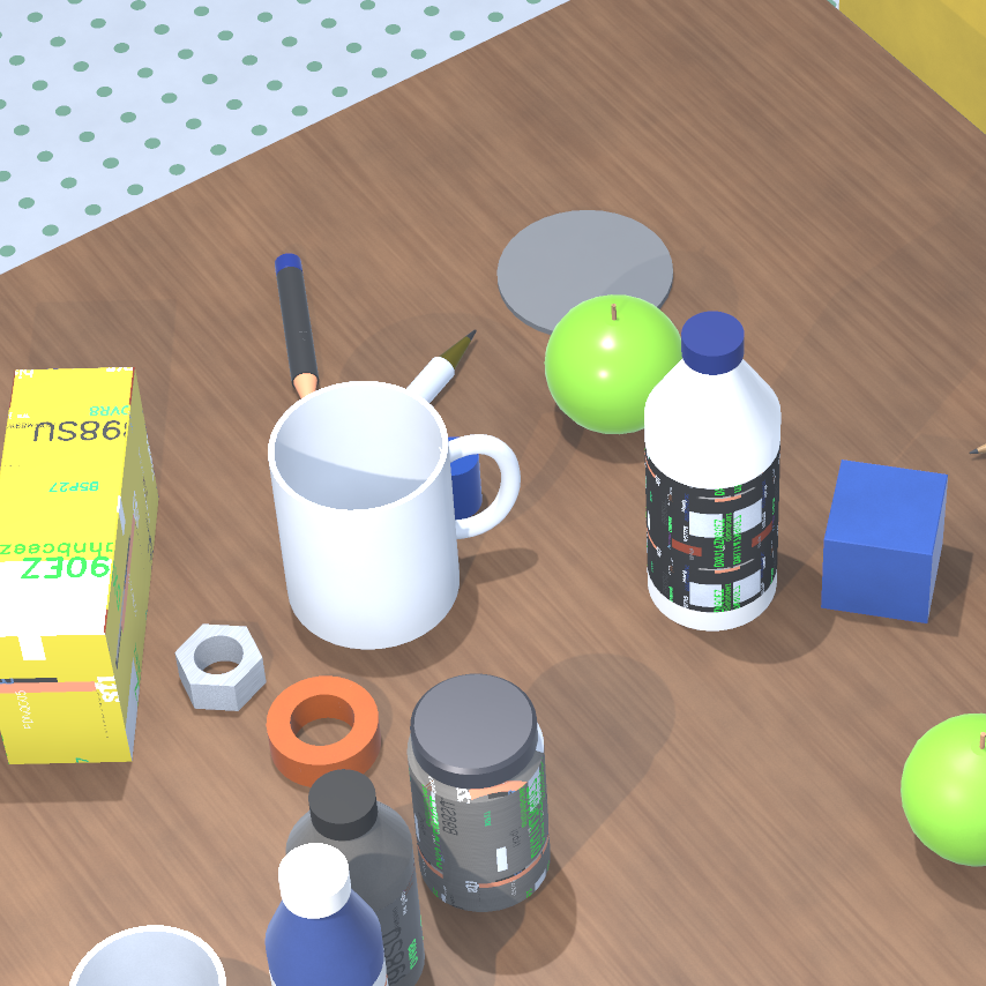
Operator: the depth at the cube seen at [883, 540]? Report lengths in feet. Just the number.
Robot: 5.6
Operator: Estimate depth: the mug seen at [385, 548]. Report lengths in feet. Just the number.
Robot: 5.5
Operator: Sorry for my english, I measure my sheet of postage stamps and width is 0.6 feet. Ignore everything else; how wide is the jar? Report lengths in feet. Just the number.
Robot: 0.2
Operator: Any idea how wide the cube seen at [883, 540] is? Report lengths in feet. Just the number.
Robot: 0.2
